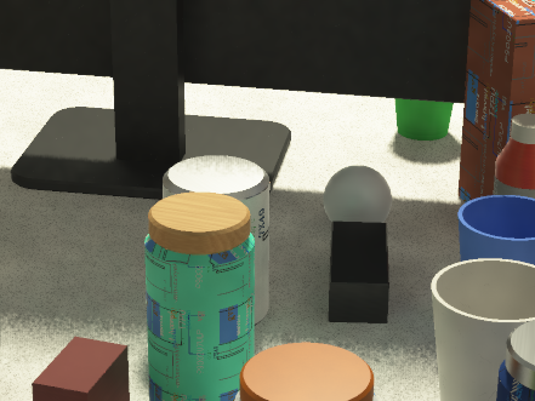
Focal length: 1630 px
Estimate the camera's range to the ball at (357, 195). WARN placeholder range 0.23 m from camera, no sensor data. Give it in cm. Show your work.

Actual span ≈ 5.3 cm
Edge pixels: (324, 192), (391, 194)
Apparent span = sqrt((391 - 324)^2 + (194 - 192)^2) = 67 px
Depth = focal length * actual span / apparent span = 1630 * 5.3 / 67 = 128.9 cm
